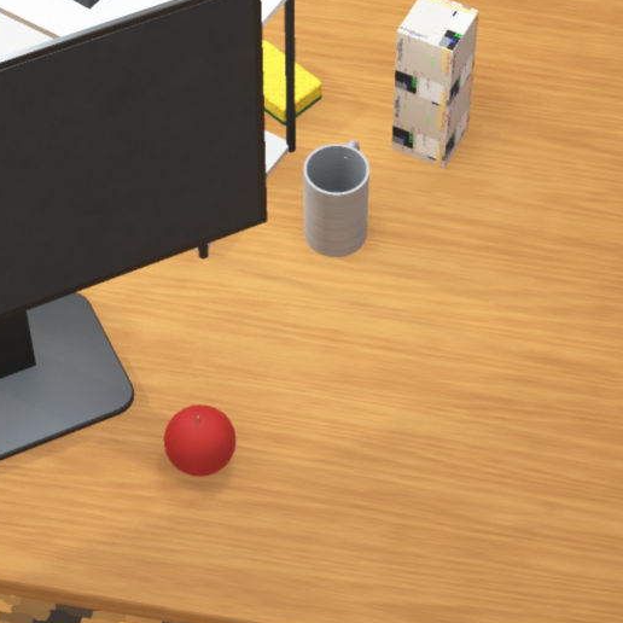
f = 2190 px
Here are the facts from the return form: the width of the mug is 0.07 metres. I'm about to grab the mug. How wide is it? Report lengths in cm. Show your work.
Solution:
True size: about 7.0 cm, as given
There's nothing to calculate: the width is 7.0 cm.
